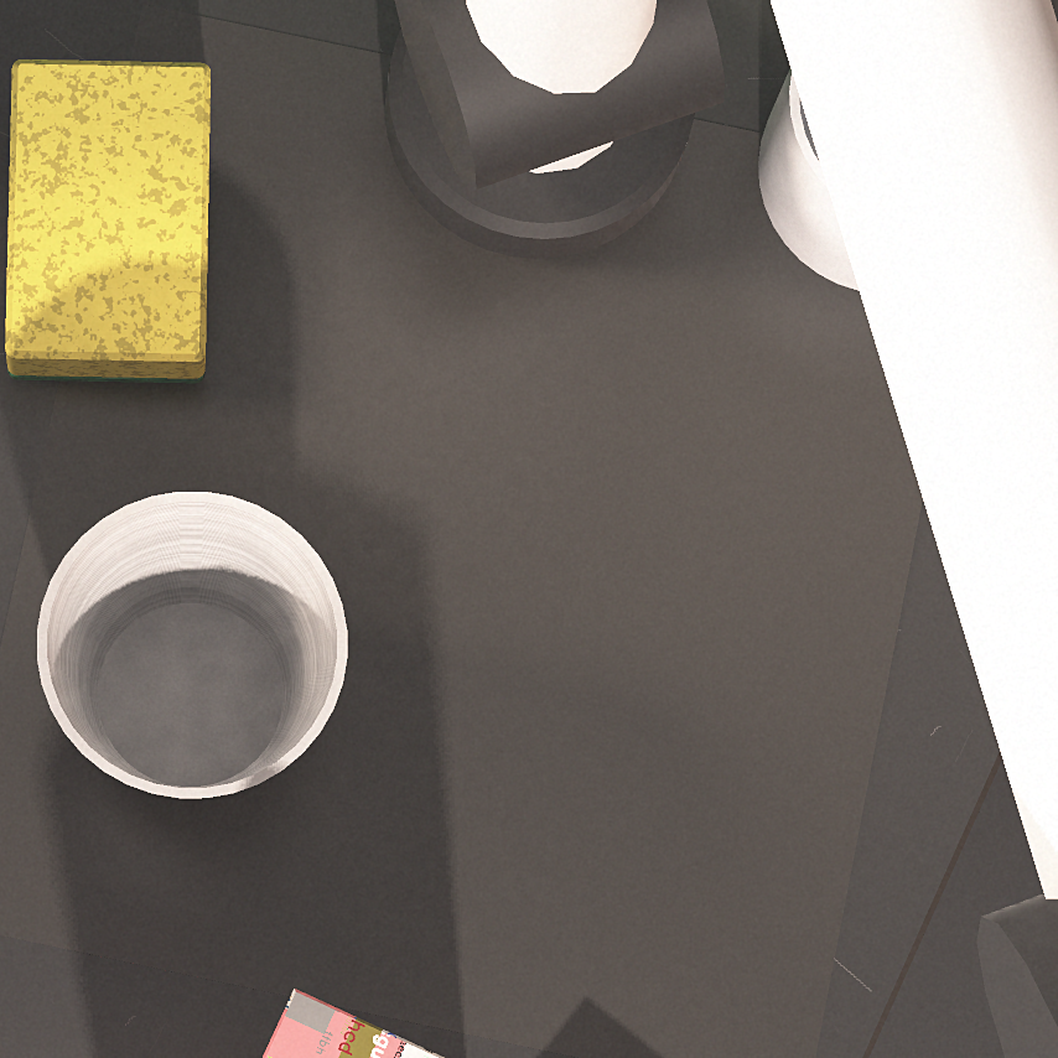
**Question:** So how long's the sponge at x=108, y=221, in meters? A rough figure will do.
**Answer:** Along its longest axis, the sponge at x=108, y=221 measures 0.1 m.

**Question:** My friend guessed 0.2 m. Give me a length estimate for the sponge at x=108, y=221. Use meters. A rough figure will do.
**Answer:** The true length of the sponge at x=108, y=221, not its pixel size, is 0.1 m.

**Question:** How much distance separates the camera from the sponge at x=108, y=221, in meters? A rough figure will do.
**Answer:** Relative to the camera, the sponge at x=108, y=221 sits at a depth of 1.7 m.

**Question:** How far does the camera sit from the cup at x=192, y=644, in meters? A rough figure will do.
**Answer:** Relative to the camera, the cup at x=192, y=644 sits at a depth of 1.7 m.

